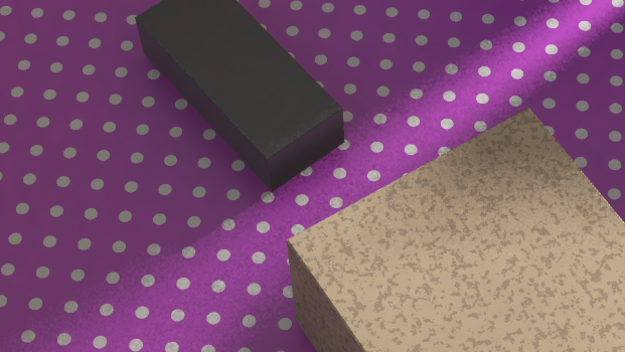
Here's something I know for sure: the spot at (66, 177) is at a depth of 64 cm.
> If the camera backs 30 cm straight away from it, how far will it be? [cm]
Going by the figure you gave, it's 94 cm.
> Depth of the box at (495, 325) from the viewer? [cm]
It's 52 cm away.
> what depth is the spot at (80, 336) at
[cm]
That's 60 cm.
